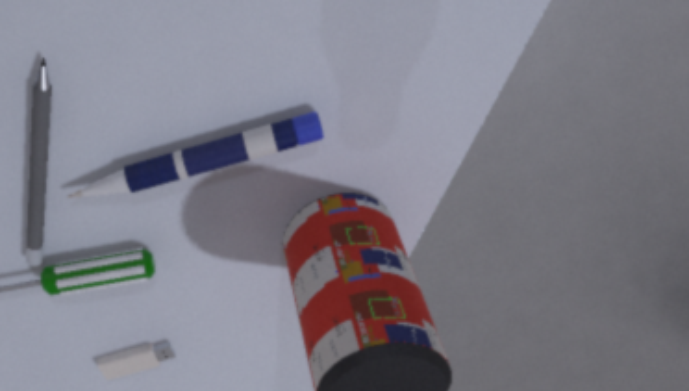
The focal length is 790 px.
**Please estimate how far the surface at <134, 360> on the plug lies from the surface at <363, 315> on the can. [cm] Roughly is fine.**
20 centimetres

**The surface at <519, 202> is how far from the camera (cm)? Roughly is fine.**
144 centimetres

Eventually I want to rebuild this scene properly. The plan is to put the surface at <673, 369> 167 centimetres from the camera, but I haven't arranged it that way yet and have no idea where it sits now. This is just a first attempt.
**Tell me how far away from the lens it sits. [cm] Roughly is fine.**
183 centimetres

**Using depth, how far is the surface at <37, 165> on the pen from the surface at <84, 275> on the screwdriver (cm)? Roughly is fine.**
8 centimetres

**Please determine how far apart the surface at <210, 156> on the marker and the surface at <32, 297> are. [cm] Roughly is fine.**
16 centimetres

